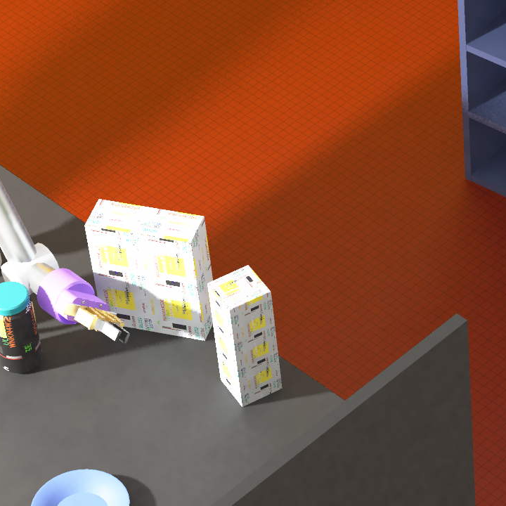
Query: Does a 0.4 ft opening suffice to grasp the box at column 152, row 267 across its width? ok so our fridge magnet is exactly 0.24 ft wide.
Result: Nope.
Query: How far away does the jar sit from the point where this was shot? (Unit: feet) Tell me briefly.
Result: 12.7 ft or so.
